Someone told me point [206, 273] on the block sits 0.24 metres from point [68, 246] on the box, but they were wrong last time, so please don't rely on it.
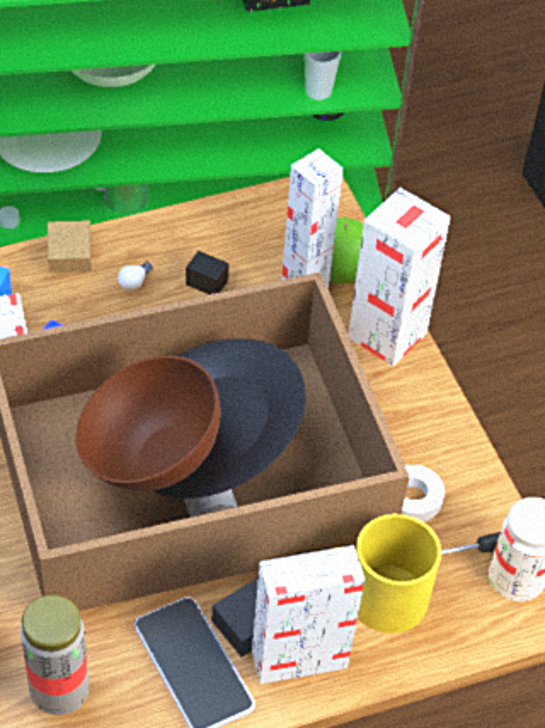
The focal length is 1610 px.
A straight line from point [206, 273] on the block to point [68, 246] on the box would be 0.18 metres long.
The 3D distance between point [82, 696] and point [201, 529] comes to 0.21 metres.
